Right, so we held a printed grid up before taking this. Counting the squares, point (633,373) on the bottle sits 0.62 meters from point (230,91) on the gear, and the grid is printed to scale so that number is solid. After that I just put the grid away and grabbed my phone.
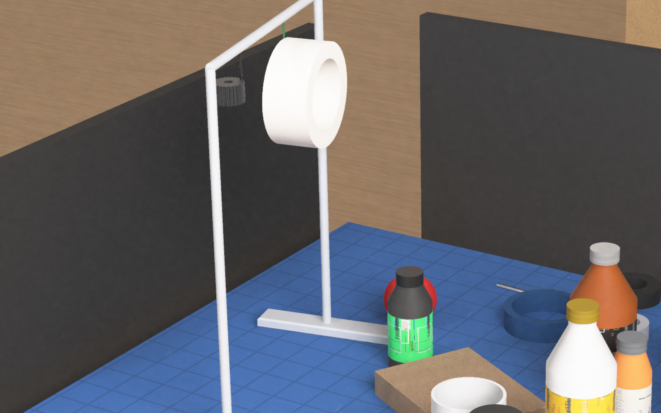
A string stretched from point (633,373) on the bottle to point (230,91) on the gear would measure 0.62 meters.
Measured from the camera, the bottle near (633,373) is 2.54 meters away.
